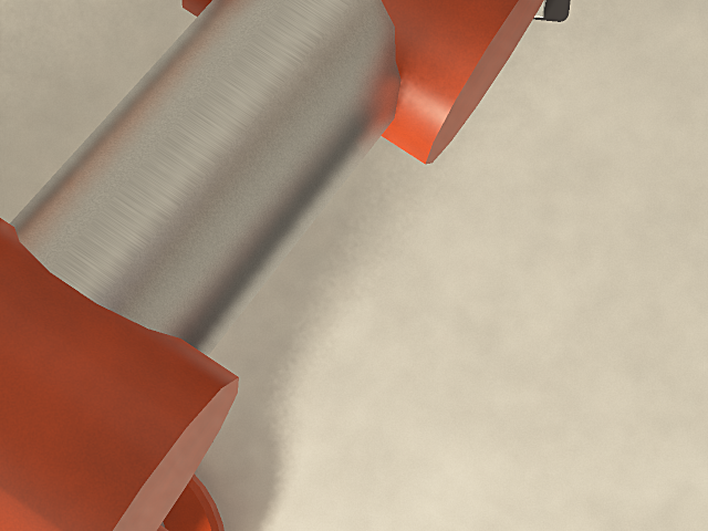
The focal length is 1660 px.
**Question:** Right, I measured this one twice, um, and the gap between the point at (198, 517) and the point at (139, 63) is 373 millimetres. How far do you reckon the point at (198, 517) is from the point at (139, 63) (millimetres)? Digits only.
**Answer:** 373

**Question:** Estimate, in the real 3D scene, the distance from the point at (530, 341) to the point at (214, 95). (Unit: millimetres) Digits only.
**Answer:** 635

